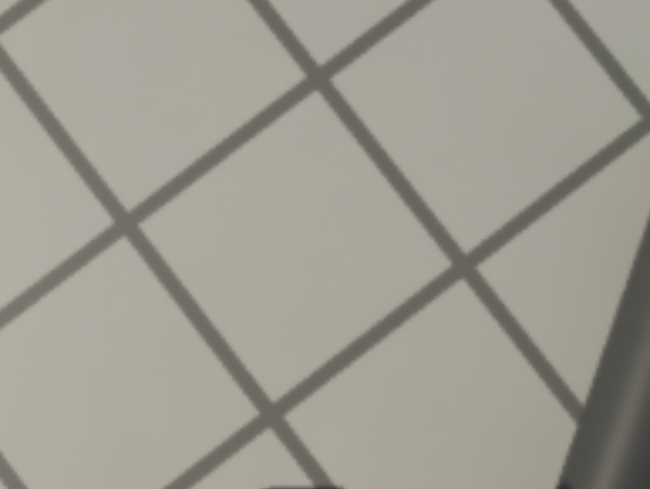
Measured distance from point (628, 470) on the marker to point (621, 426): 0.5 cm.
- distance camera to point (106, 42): 16.8 cm
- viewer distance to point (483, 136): 16 cm
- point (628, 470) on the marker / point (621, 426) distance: 0.5 cm
